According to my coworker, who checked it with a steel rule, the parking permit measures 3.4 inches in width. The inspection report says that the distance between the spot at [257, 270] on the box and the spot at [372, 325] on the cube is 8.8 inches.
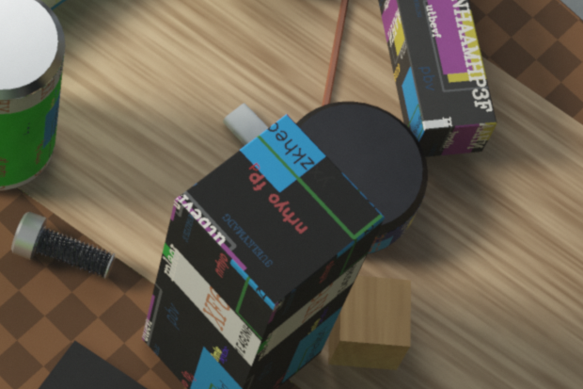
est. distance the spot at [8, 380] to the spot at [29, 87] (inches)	8.3
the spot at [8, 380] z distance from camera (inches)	55.5
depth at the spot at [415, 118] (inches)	59
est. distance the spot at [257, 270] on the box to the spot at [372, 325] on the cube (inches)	8.8
